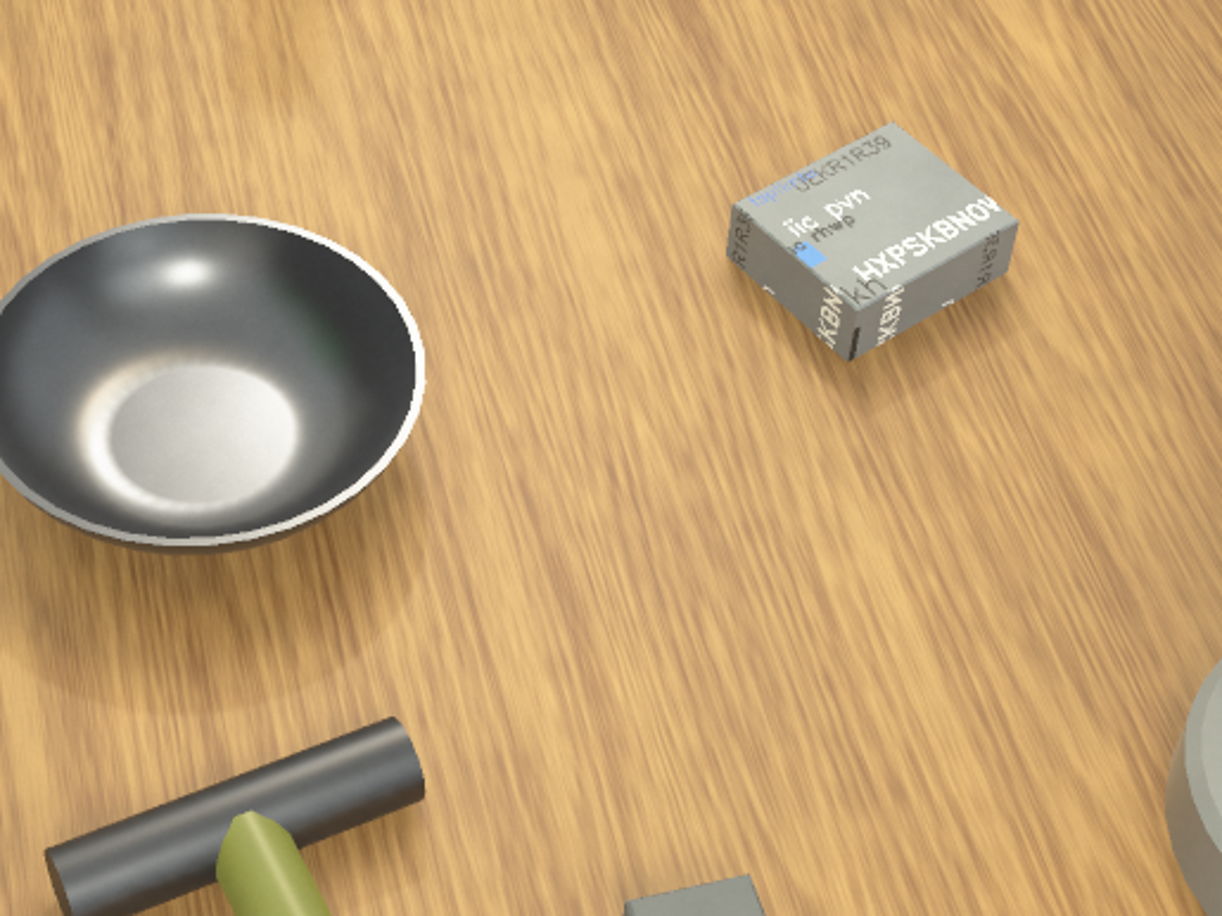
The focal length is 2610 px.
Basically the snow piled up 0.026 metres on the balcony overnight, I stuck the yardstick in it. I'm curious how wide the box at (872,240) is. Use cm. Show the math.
Depth: about 94.2 cm
Edges: (771, 294), (967, 183)
Span in pixels = sqrt((967 - 771)^2 + (294 - 183)^2) = 225 px
True span = depth * span in pixels / focal length = 94.2 * 225 / 2610 = 8.1 cm
